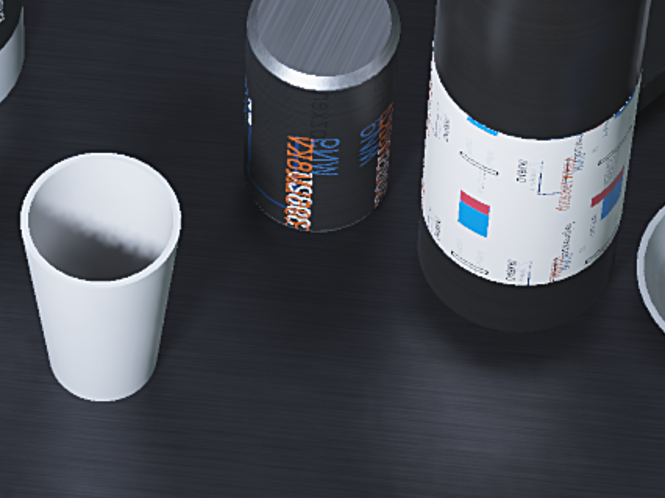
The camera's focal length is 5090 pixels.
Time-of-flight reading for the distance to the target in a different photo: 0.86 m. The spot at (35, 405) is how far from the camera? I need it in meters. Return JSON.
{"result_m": 2.22}

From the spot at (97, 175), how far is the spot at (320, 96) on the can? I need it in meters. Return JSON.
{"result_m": 0.1}

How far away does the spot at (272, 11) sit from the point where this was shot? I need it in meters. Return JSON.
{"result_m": 2.18}

